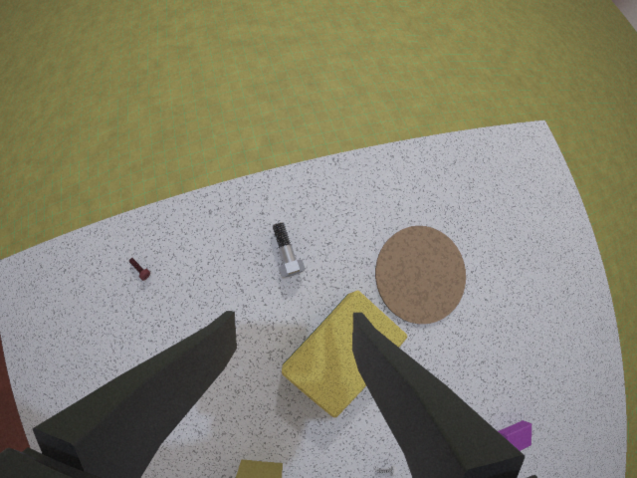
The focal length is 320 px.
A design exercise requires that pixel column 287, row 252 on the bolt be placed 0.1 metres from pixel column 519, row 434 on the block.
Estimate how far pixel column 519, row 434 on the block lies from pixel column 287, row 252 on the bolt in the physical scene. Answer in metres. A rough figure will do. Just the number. 0.31
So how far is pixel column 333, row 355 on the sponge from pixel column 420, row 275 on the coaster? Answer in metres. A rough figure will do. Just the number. 0.12
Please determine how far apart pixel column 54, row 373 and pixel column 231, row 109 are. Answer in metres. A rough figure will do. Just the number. 0.96
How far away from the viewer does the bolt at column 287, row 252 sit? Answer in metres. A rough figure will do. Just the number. 0.28
